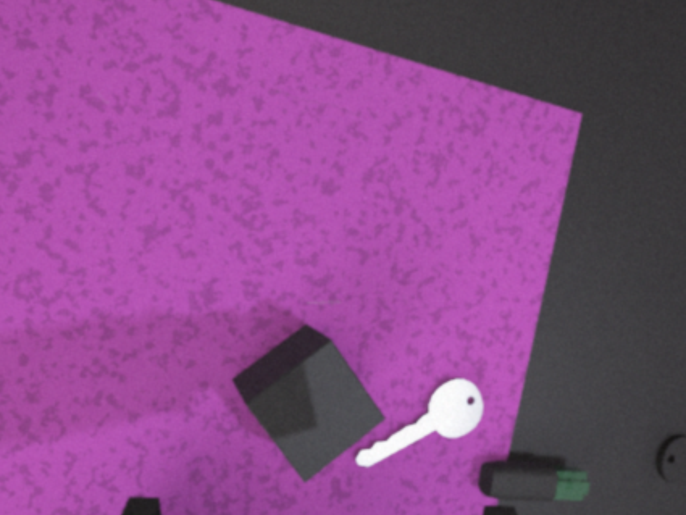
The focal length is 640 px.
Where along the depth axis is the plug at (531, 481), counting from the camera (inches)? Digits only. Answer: 9.7
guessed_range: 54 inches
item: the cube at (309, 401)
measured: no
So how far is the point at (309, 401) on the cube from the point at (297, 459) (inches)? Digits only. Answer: 0.7
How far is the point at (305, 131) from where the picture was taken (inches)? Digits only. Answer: 8.9
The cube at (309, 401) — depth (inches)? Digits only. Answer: 7.7
